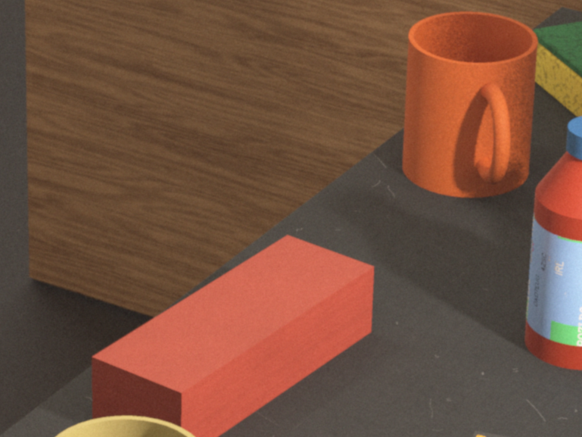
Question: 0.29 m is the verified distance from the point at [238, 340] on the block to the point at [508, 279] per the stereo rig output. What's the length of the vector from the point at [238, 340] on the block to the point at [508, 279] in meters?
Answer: 0.29 m

